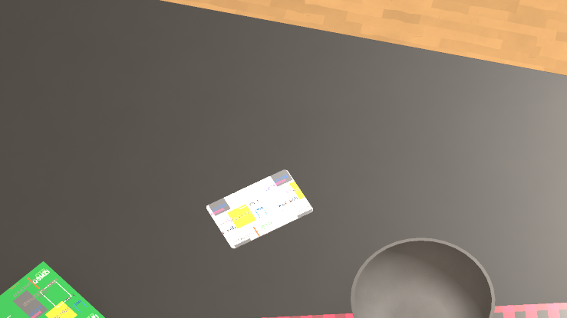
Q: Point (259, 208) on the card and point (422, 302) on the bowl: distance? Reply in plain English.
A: They're about 0.18 meters apart.
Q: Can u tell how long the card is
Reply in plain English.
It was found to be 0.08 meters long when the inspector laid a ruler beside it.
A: 0.08 meters.
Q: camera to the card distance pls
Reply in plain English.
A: It's 1.68 meters away.
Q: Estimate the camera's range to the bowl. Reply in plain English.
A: The depth is 1.62 meters.
